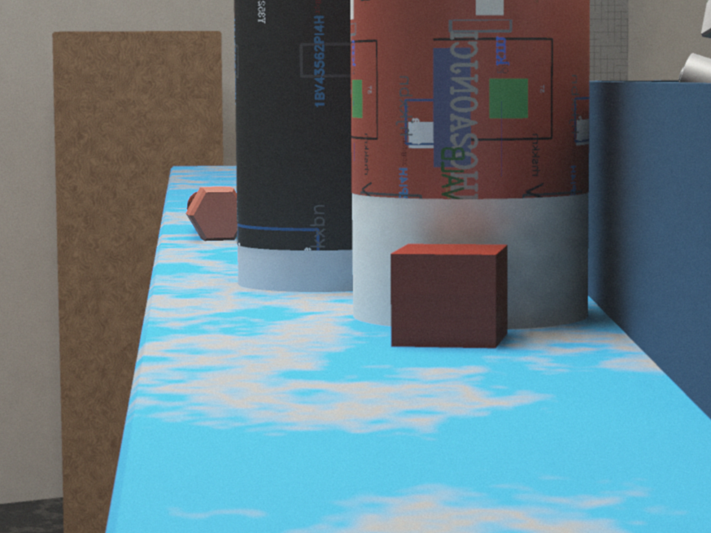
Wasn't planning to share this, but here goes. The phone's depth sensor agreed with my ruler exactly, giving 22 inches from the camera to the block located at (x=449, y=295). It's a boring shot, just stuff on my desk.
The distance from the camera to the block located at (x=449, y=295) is 22 inches.
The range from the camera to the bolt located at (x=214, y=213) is 36.8 inches.
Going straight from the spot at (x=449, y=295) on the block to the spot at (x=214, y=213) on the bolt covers 15.3 inches.
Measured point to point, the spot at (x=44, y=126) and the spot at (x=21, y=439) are 25.3 inches apart.
